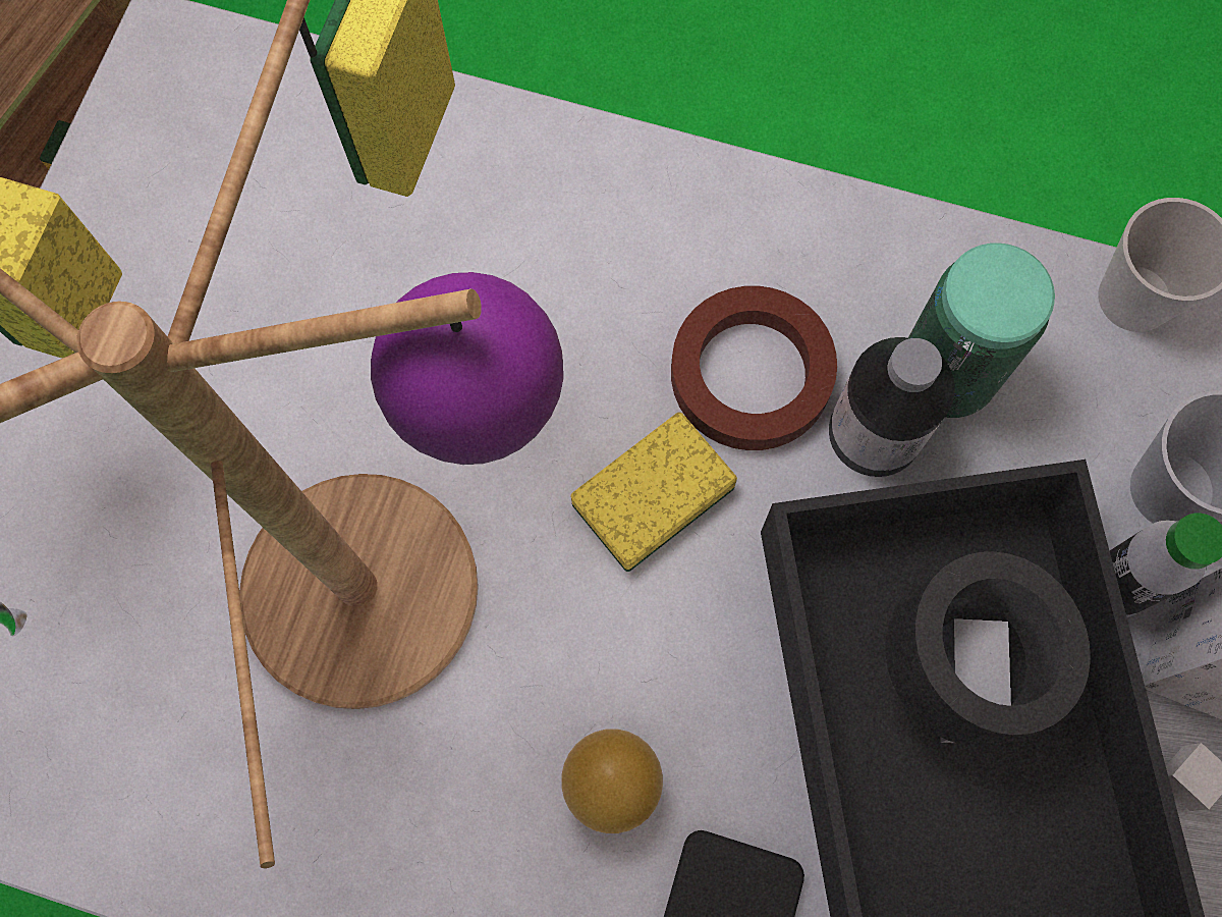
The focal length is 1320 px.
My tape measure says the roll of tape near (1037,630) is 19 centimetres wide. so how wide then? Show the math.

Actual size ≈ 19.0 cm, as given
So the width is 19.0 cm.
